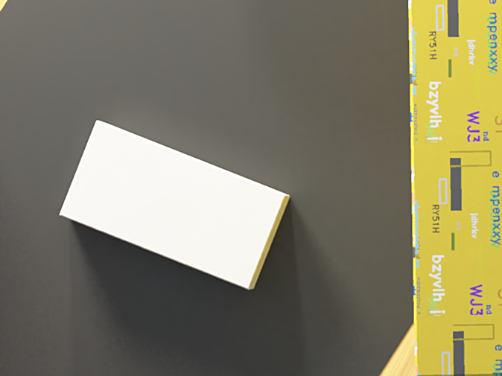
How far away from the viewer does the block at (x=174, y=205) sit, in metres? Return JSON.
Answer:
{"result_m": 1.28}
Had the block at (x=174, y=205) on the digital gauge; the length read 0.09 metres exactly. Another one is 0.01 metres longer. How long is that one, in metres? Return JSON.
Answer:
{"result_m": 0.1}
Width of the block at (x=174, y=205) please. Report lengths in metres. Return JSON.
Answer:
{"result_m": 0.04}
